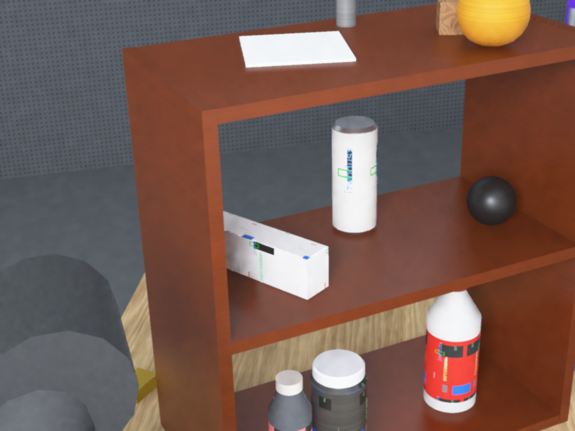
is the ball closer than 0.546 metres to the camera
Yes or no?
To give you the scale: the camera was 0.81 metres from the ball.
no

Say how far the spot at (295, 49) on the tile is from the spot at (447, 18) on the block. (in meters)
0.127

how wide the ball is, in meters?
0.043

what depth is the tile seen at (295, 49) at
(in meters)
0.716

